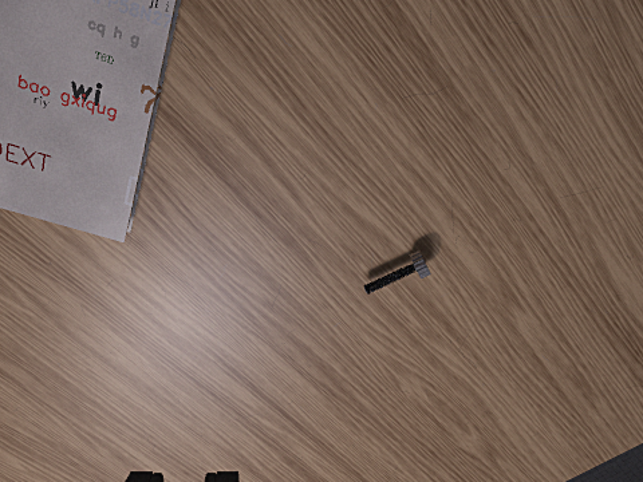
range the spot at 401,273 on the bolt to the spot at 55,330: 20.1 cm
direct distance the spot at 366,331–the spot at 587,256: 12.9 cm
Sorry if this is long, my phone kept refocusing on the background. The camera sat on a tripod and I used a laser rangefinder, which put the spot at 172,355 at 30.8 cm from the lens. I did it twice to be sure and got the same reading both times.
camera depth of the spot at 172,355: 30.8 cm
